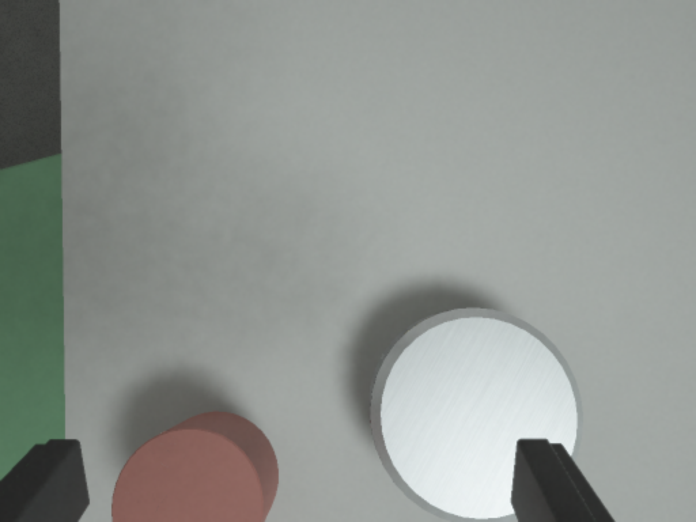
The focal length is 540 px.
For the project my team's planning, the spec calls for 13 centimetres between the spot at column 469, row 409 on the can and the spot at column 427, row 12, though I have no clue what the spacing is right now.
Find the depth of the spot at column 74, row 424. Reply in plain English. Seen from the camera, the spot at column 74, row 424 lies at a depth of 24.8 centimetres.
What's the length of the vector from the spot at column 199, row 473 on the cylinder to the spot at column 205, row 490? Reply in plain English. The vector from the spot at column 199, row 473 on the cylinder to the spot at column 205, row 490 has a length of 0.6 centimetres.
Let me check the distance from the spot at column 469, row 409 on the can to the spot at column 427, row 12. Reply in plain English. Between the spot at column 469, row 409 on the can and the spot at column 427, row 12, the distance is 19.3 centimetres.
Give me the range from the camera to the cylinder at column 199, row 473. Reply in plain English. Measured from the camera, the cylinder at column 199, row 473 is 20.4 centimetres away.
